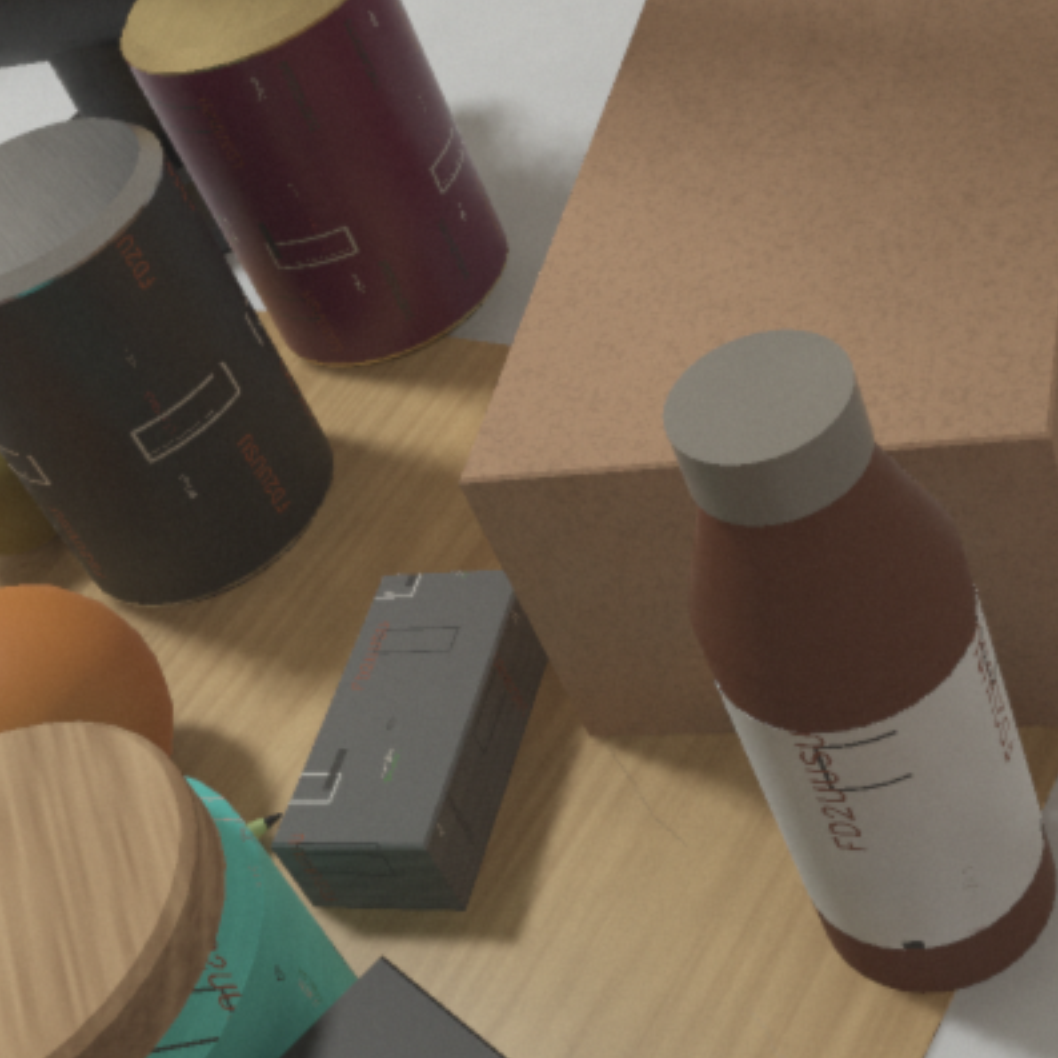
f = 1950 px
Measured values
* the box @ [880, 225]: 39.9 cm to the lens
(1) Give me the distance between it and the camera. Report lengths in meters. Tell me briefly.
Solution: That's 0.399 m.
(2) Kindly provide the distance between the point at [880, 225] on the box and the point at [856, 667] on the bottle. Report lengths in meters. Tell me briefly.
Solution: 0.127 m
